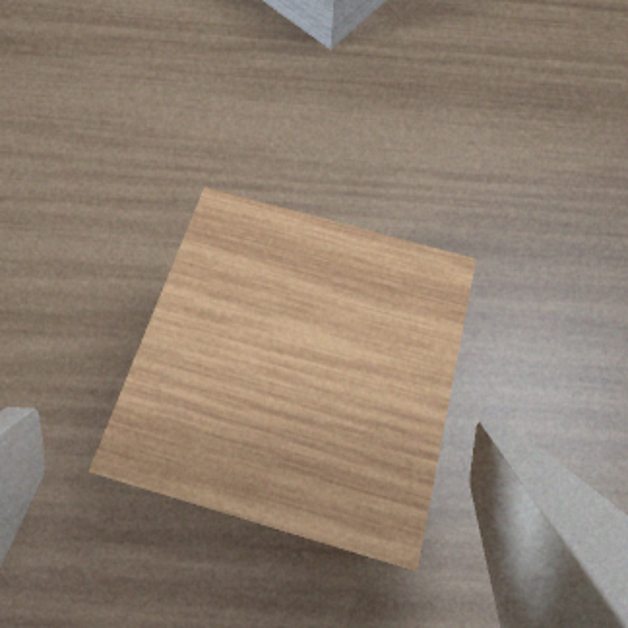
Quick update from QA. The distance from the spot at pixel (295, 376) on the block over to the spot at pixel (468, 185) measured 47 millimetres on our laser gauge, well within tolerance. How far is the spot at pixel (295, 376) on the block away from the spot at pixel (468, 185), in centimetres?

It's 4.7 centimeters.

